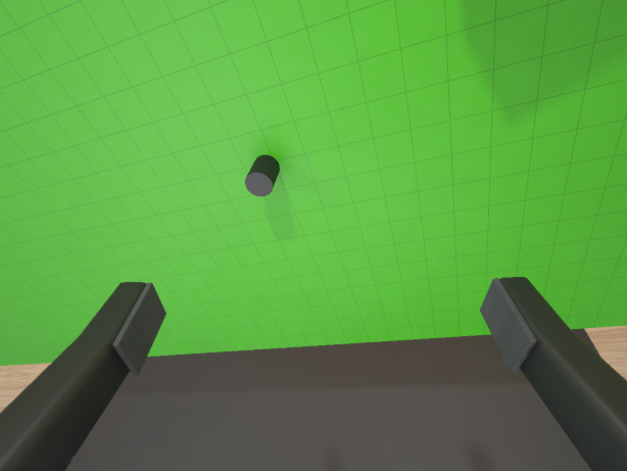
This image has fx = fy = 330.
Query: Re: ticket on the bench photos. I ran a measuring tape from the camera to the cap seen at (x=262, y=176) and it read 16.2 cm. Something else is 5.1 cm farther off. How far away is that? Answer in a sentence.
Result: Going by the figure you gave, it's 21.3 cm.
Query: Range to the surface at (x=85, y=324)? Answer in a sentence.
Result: It's 31.4 cm away.
